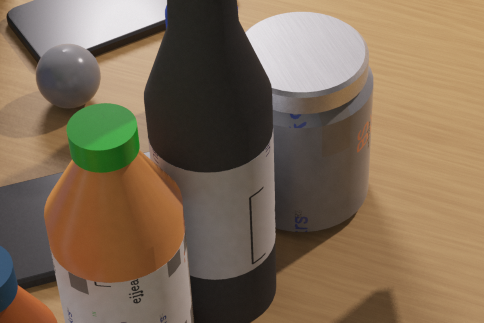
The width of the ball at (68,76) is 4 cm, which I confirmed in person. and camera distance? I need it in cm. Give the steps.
Actual size ≈ 4.0 cm, as given
Edge pixels: (45, 53), (91, 99)
Size in pixels = √((91 − 45)² + (99 − 53)²) = 65 px
Focal length ≈ 1280 px
Depth = focal length × actual size ÷ size in pixels = 1280 × 4.0 ÷ 65 = 78.8 cm
